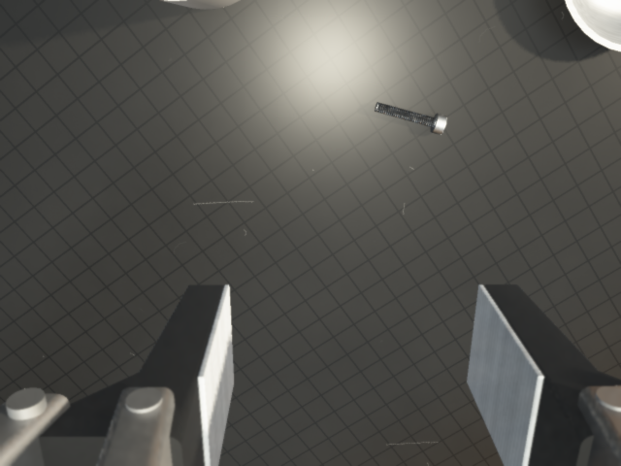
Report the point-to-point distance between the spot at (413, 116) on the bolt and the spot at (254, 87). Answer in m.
0.092 meters
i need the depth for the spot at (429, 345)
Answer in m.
0.383 meters
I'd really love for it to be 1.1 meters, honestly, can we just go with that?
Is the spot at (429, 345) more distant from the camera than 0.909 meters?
No
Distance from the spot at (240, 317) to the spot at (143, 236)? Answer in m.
0.081 meters
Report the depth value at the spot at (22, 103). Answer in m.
0.326 meters
